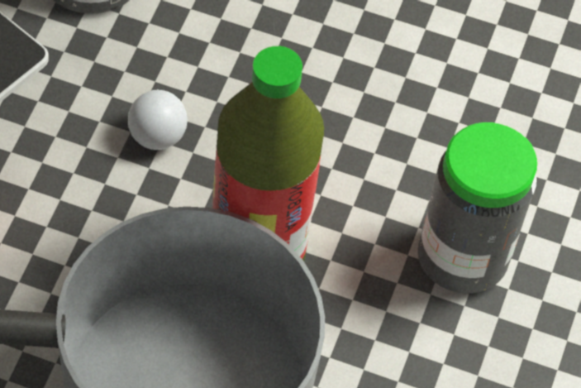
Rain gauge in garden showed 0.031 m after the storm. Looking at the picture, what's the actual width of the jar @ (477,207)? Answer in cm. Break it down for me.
Distance ≈ 121.7 cm
Endpoints: (431, 192), (522, 222)
Size in pixels = √((522 − 431)² + (222 − 192)²) = 96 px
Focal length ≈ 1850 px
Real size = distance × size in pixels ÷ focal length = 121.7 × 96 ÷ 1850 = 6.3 cm
